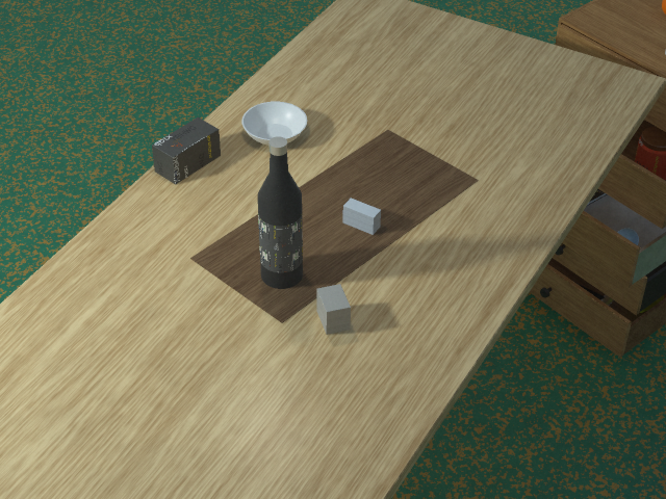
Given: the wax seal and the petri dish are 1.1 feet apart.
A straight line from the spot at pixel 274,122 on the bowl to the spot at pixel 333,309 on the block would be 2 feet long.
